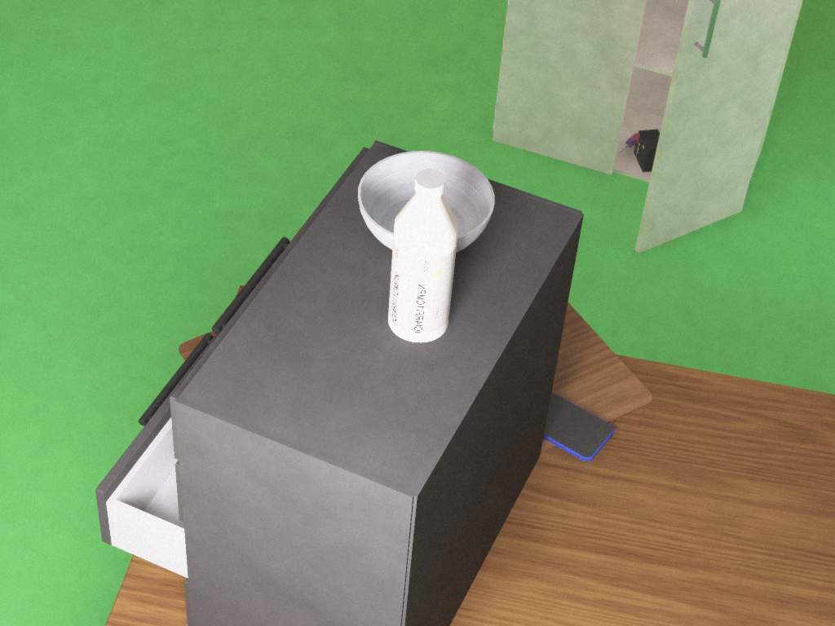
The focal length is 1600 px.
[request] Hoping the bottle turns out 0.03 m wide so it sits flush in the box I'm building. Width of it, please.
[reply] 0.06 m
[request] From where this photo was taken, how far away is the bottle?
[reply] 1.63 m
